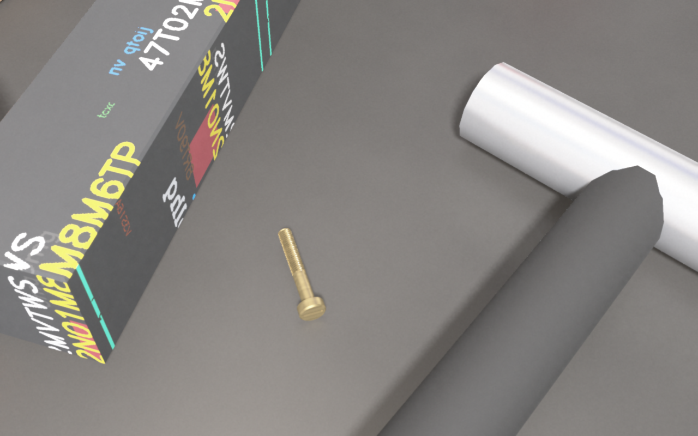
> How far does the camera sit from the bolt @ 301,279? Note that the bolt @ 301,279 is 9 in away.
The range from the camera to the bolt @ 301,279 is 9 in.
